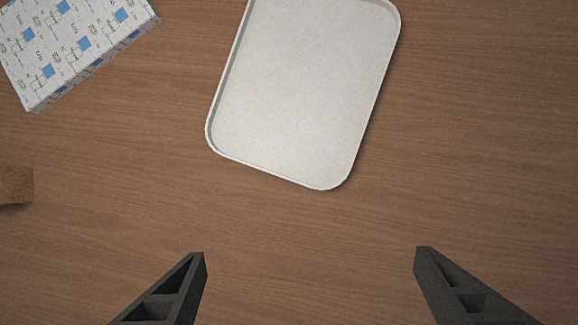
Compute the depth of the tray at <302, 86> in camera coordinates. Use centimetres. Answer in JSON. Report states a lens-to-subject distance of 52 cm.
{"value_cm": 52}
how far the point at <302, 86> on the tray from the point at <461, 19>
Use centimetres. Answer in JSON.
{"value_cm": 27}
